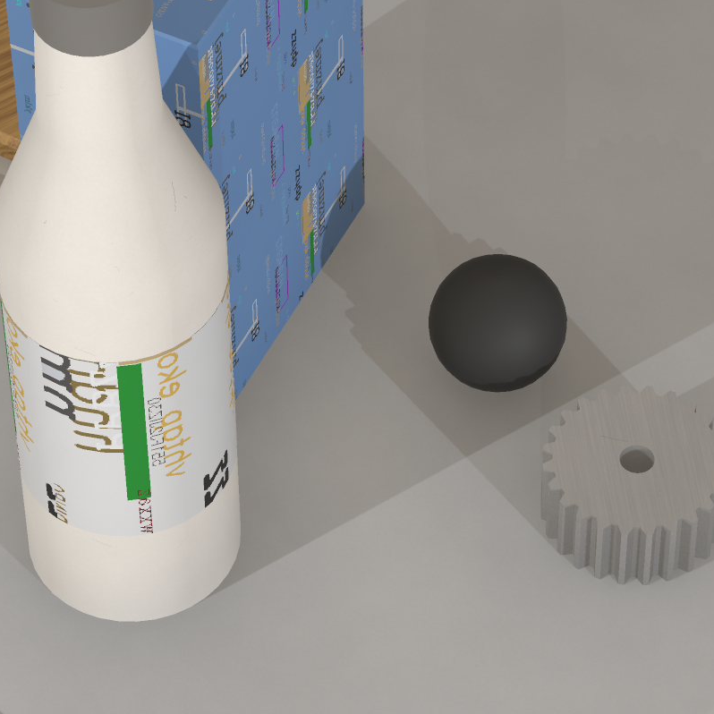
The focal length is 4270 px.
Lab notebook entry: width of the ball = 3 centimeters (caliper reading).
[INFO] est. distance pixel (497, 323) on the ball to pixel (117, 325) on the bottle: 12 centimeters
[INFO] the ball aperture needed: 3 centimeters
